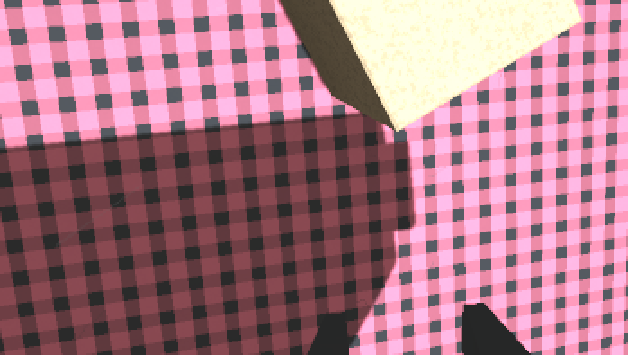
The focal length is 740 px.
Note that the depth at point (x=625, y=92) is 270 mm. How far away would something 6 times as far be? 1620 mm
